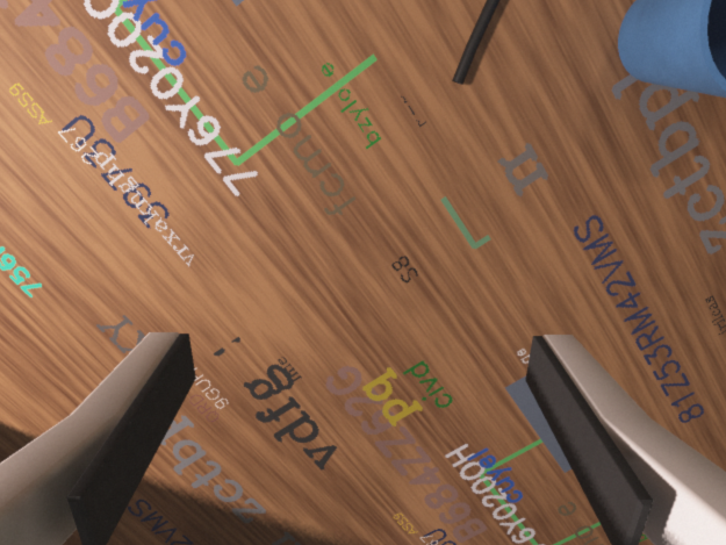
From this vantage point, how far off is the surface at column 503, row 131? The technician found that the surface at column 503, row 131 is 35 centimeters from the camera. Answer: 35 centimeters.
